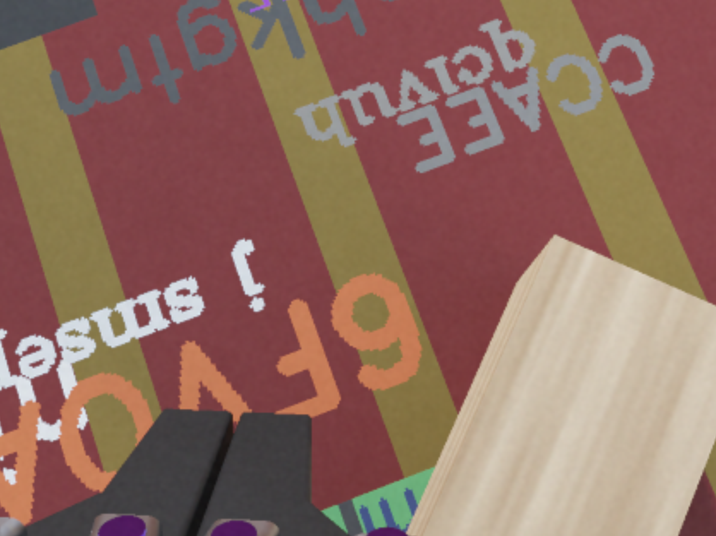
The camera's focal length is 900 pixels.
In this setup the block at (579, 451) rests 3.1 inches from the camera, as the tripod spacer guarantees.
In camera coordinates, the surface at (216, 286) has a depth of 4.5 inches.
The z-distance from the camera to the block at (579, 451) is 3.1 inches.
